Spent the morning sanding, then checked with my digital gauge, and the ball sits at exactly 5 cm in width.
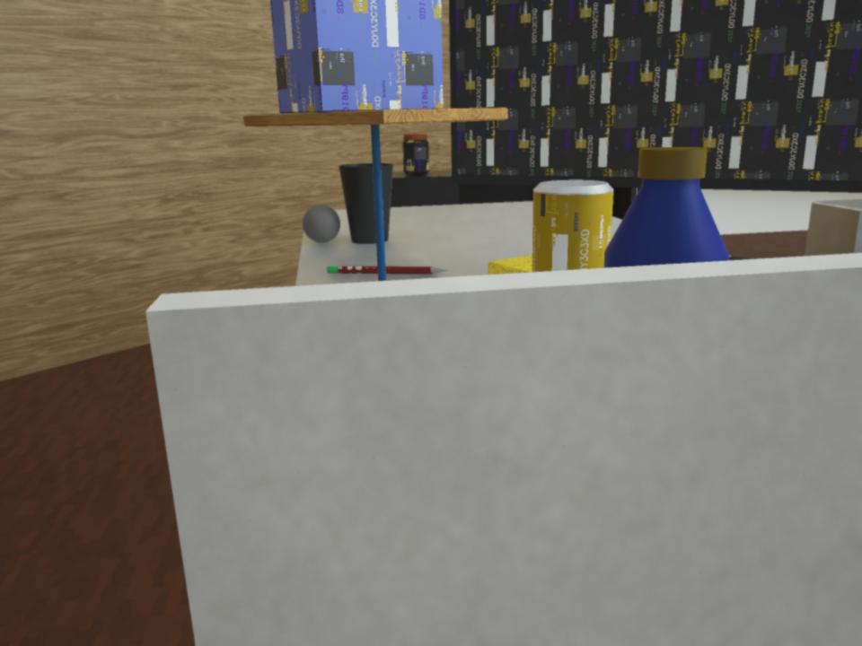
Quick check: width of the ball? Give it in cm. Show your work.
True size = 5.0 cm, as given
So the width is 5.0 cm.
